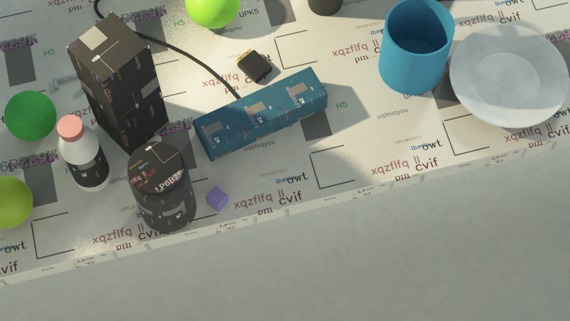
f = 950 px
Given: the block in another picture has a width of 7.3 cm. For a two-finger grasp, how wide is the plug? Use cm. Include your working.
Depth ≈ 129.3 cm
Edges: (242, 54), (264, 76)
Apparent span = √((264 - 242)² + (76 - 54)²) = 31 px
True span = depth · apparent span / focal length = 129.3 · 31 / 950 = 4.2 cm
